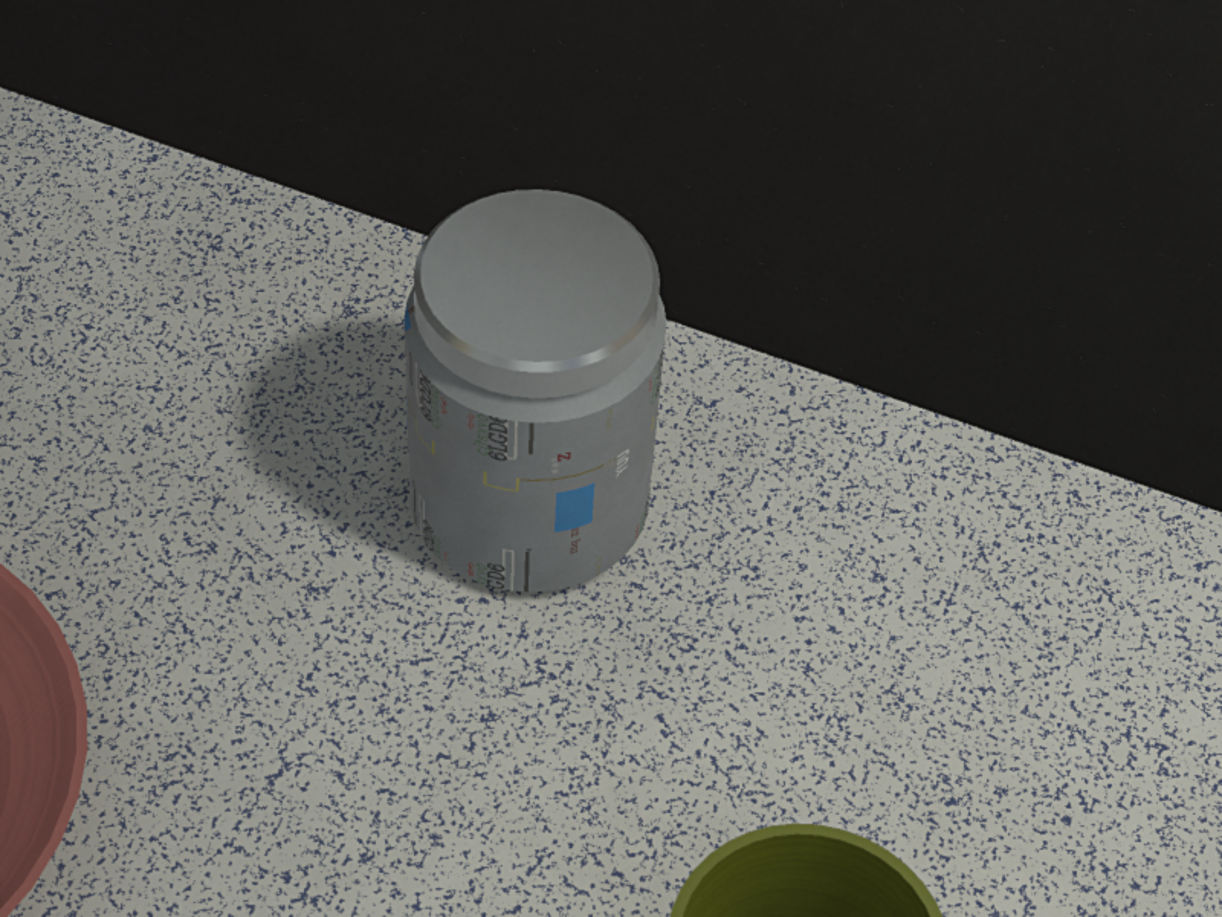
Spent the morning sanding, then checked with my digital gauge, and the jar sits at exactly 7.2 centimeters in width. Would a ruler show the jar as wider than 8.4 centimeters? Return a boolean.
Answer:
false
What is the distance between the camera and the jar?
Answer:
roughly 66.1 centimeters
